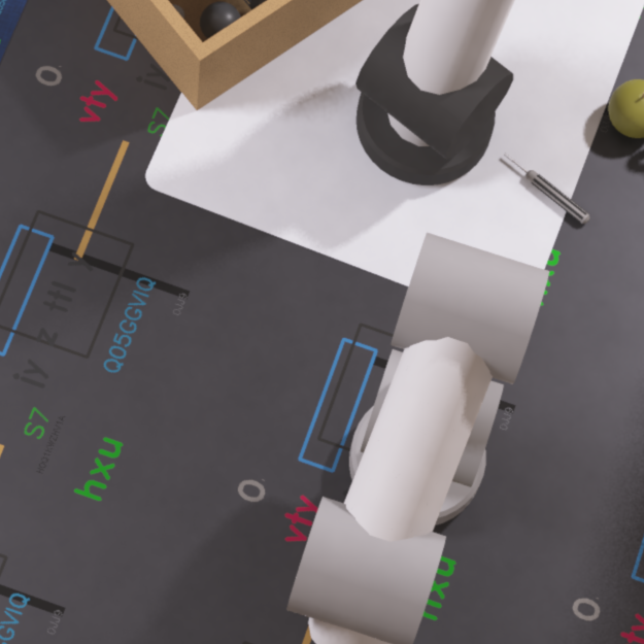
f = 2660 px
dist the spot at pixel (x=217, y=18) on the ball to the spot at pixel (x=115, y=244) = 0.26 m.
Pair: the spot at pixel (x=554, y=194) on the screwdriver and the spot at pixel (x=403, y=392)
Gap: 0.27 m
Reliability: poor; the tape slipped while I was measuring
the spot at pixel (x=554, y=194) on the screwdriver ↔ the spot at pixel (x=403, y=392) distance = 0.55 m.
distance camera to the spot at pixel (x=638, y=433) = 2.63 m.
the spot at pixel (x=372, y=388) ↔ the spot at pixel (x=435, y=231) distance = 0.18 m.
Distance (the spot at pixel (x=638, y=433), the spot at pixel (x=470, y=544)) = 0.21 m.
